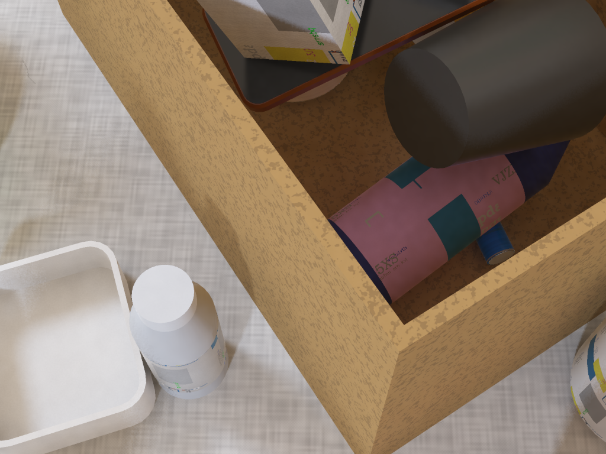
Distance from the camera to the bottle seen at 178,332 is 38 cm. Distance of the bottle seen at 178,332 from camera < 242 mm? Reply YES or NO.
NO
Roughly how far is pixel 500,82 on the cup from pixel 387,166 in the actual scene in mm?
151
